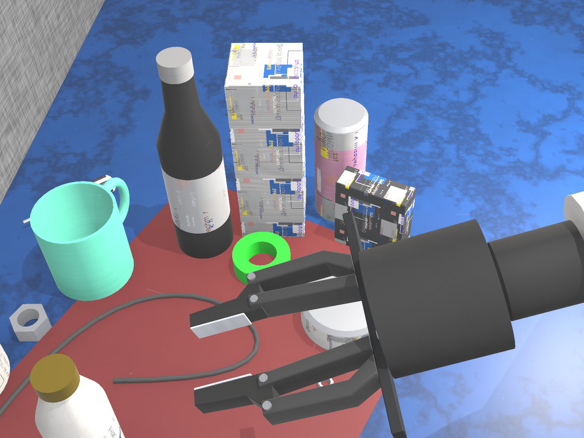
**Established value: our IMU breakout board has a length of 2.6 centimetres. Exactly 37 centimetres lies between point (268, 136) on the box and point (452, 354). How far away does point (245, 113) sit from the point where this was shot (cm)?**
Depth: 67.3 centimetres.

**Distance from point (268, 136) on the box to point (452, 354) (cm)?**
I get 37 centimetres.

